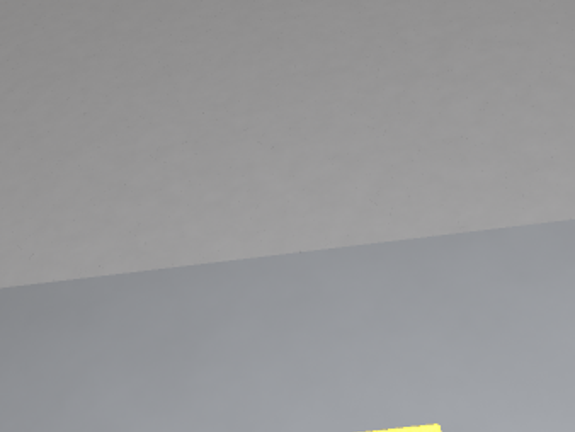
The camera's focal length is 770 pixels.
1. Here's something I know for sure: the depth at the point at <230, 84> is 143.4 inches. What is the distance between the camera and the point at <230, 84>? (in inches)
143.4
